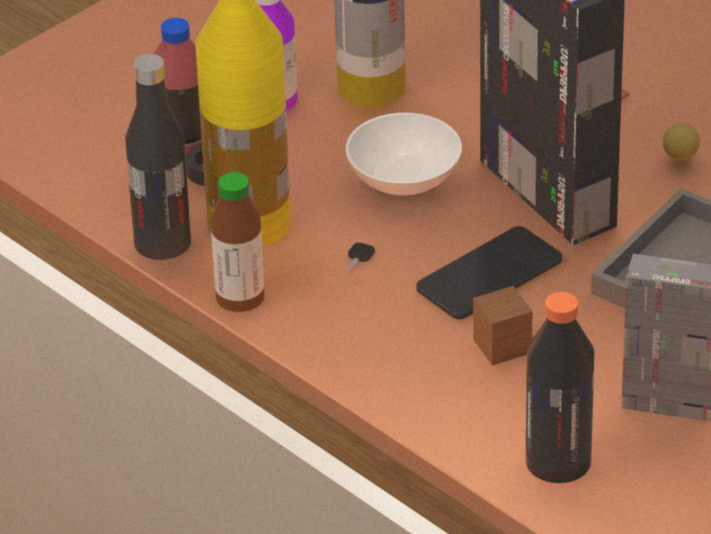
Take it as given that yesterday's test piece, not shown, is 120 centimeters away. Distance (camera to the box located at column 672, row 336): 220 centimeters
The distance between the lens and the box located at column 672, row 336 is 220 centimeters.
